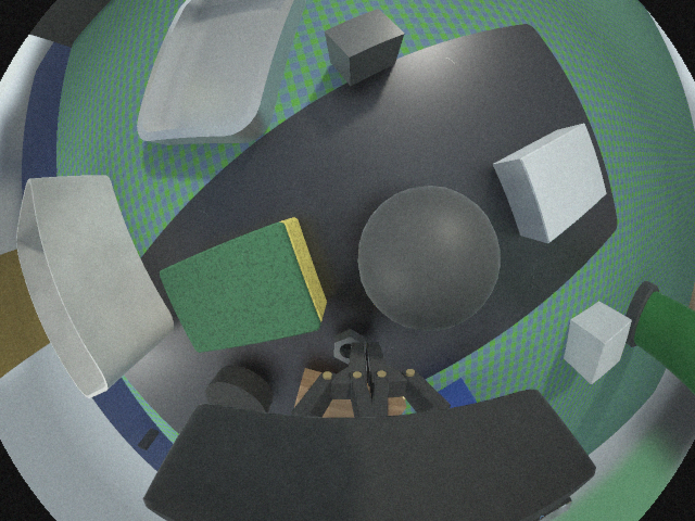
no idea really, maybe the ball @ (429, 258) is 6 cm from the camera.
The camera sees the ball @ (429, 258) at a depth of 8 cm.
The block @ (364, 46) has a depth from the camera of 8 cm.
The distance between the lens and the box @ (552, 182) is 10 cm.
